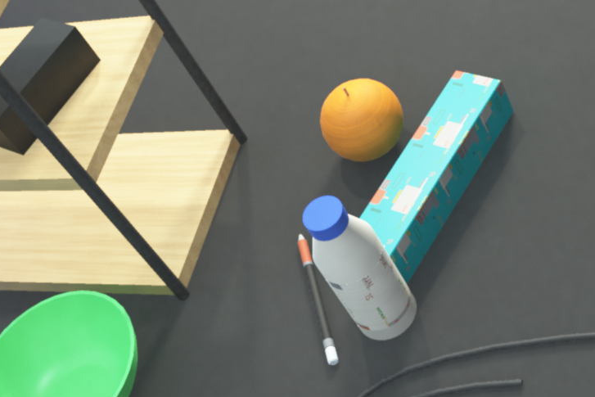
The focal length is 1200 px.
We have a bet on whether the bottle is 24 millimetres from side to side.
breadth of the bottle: 47 millimetres
